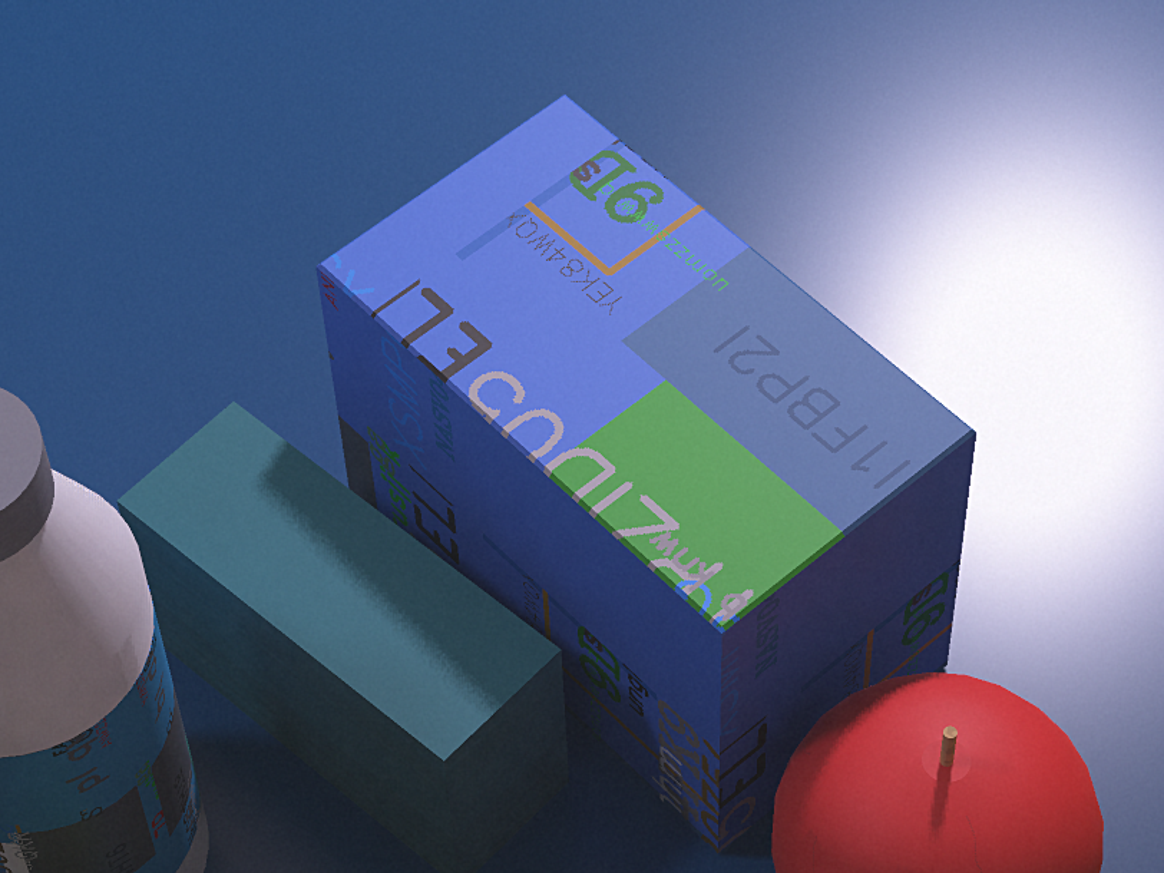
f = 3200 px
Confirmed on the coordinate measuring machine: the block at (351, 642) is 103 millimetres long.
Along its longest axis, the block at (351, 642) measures 103 millimetres.
